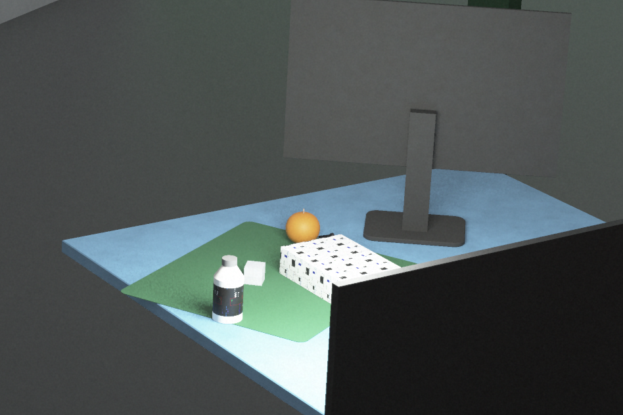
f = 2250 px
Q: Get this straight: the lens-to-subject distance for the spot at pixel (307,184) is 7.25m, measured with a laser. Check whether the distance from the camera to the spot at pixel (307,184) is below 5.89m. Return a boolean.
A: False
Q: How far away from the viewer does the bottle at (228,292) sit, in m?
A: ~4.37m
